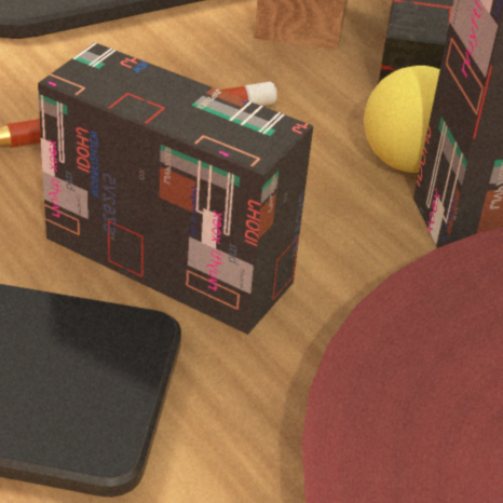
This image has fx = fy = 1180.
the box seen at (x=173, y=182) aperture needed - 9 centimeters
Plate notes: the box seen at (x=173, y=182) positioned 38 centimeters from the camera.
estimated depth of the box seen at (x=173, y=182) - 38 centimeters
